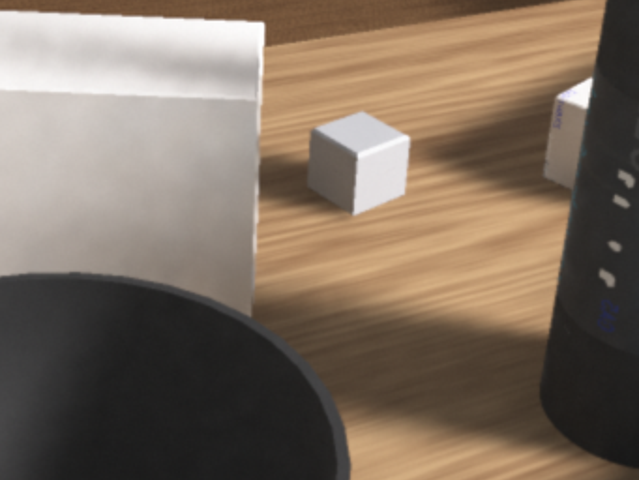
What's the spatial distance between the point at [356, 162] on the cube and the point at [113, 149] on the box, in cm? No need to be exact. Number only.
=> 13
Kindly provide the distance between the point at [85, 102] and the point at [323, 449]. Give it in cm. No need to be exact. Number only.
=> 12
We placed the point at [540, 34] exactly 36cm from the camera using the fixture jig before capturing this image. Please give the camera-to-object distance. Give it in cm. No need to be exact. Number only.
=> 36
